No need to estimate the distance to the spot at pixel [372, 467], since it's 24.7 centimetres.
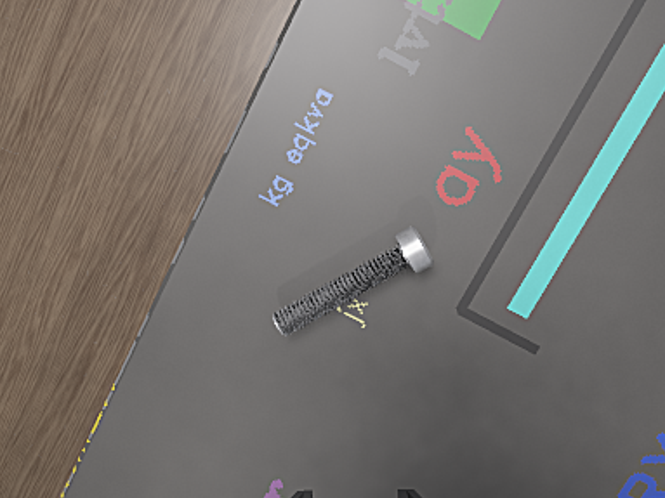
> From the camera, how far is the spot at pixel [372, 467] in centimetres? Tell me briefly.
24.7 centimetres.
